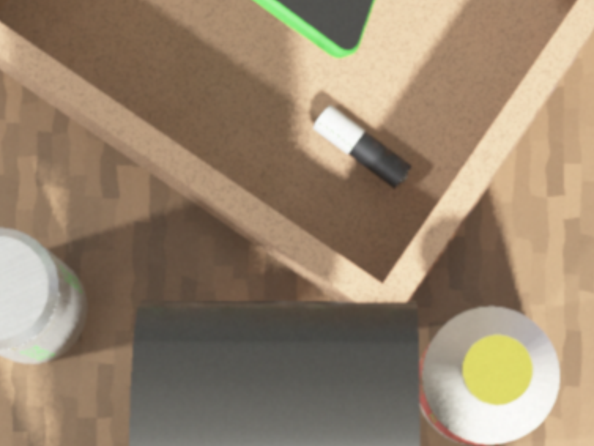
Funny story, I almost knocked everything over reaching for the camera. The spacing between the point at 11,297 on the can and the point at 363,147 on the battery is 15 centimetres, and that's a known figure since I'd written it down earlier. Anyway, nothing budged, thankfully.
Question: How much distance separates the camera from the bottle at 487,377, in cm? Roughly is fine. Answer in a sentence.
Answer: The bottle at 487,377 sits 75 centimetres from the camera.

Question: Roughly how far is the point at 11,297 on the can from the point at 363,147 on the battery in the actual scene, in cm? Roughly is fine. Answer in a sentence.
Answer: The segment joining the point at 11,297 on the can and the point at 363,147 on the battery has a length of 15 centimetres.

